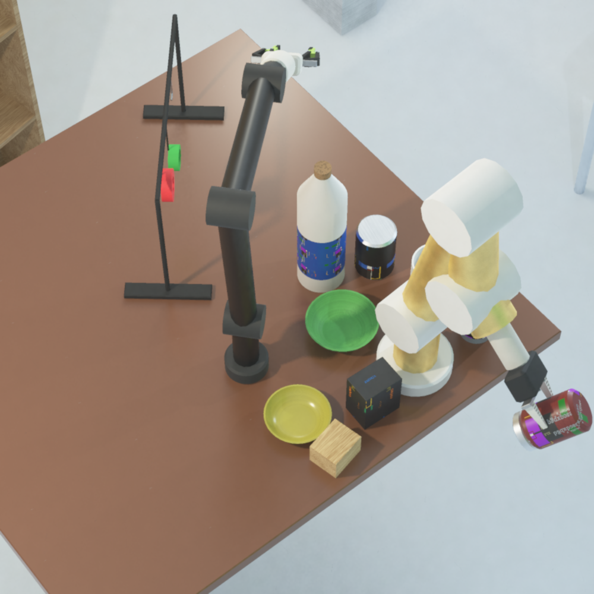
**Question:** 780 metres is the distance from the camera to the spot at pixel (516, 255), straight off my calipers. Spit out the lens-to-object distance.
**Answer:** About 4.07 metres, going by the photo. Is 780 metres a typo?

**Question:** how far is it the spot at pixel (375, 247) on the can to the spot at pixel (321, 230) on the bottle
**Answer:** 0.13 metres

